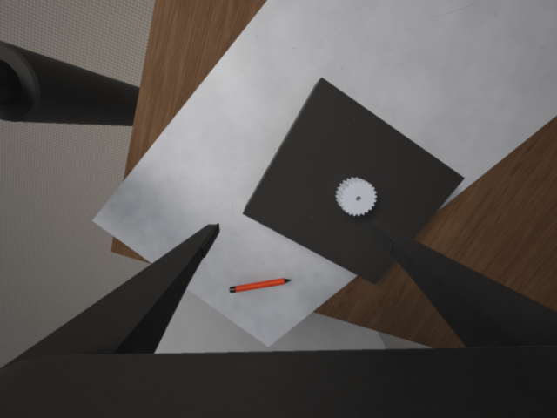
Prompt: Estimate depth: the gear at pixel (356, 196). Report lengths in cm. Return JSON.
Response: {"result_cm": 28.6}

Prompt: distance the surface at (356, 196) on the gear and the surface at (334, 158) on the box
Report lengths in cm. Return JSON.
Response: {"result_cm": 5.6}

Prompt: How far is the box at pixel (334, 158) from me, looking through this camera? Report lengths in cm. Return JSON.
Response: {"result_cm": 29.4}

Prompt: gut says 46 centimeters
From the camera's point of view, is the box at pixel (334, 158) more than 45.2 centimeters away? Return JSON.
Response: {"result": false}

